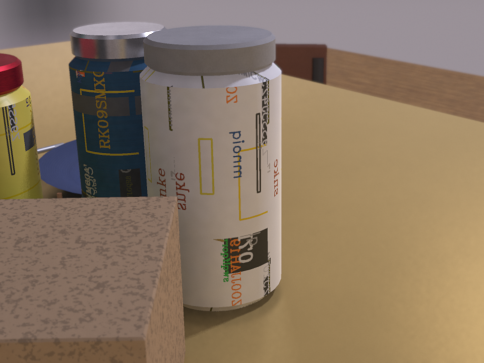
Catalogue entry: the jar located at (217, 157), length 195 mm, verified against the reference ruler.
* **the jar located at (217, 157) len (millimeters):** 195
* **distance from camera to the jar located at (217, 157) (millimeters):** 455
